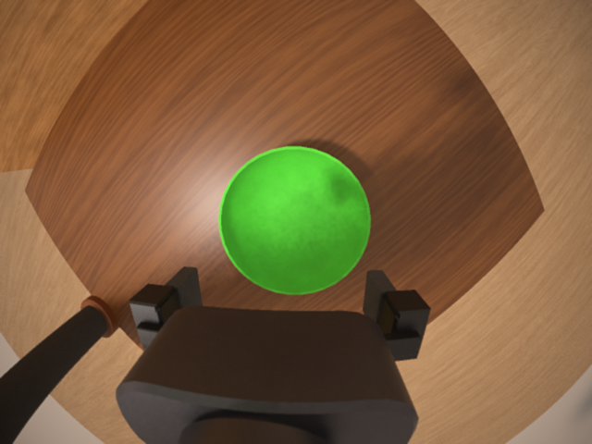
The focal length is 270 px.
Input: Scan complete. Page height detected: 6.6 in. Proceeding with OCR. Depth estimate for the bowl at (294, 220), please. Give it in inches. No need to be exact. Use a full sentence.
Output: The camera sees the bowl at (294, 220) at a depth of 14 in.
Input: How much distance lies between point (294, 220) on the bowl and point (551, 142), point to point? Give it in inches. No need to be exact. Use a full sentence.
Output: The straight-line distance between point (294, 220) on the bowl and point (551, 142) is 77 in.
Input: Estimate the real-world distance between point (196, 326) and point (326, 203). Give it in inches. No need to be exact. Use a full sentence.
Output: In the real scene, point (196, 326) and point (326, 203) are separated by 11 in, point to point.
